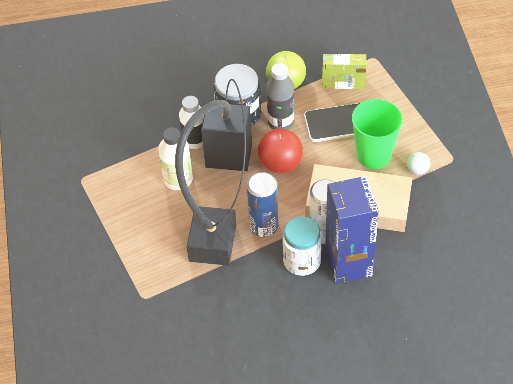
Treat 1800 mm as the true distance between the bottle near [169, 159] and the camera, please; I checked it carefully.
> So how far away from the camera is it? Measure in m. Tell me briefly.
The depth is 1.8 meters.
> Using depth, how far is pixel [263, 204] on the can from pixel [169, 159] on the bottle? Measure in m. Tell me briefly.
Straight line: 0.18 meters.
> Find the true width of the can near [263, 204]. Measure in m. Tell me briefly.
0.05 meters wide.
